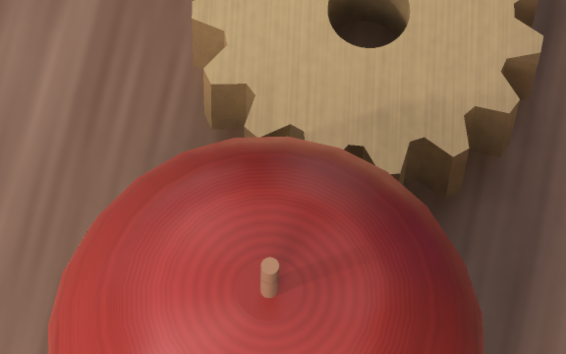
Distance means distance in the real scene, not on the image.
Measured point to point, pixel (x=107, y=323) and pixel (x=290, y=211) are 3 cm apart.
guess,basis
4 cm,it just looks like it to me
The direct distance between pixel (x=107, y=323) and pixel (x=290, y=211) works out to 3 cm.
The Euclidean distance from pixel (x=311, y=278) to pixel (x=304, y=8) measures 7 cm.
